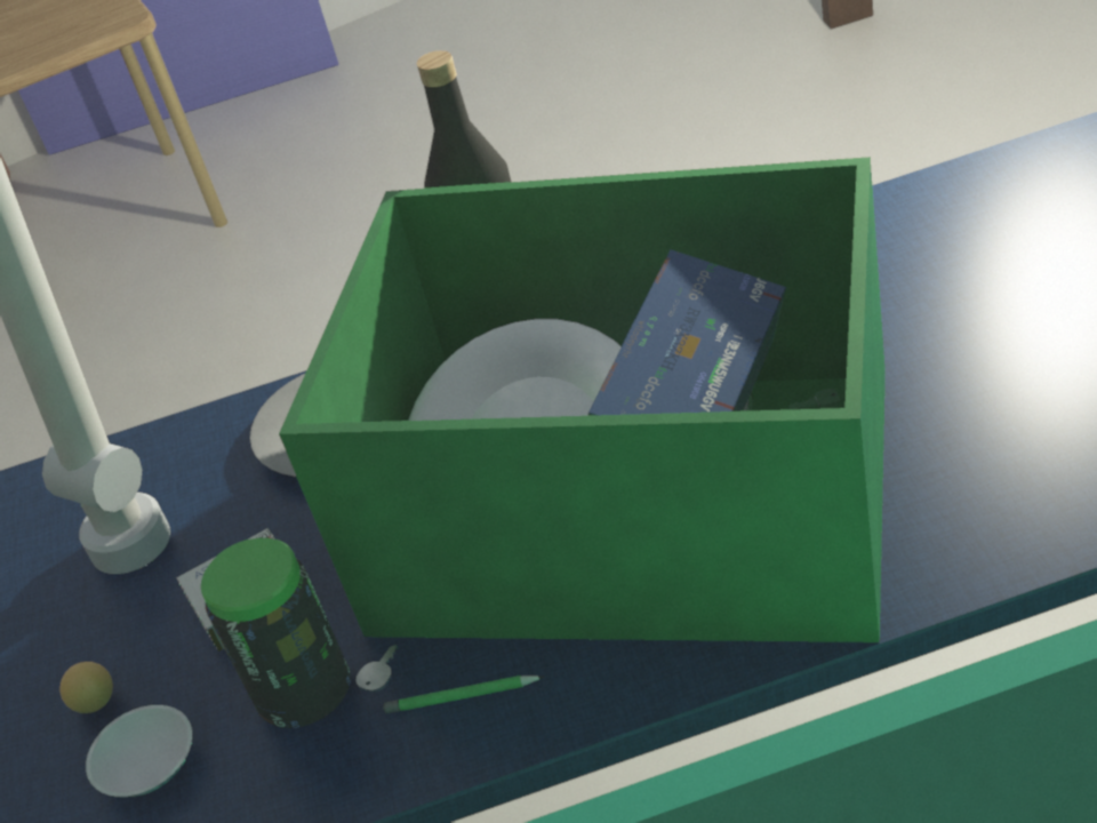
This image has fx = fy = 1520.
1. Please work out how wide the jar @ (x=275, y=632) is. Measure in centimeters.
7.3cm
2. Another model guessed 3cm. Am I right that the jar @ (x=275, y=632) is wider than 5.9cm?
yes
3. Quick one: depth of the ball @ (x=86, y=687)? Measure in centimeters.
117.8cm
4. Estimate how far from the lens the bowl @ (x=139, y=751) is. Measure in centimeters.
115.8cm
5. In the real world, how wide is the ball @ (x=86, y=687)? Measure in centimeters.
3.8cm
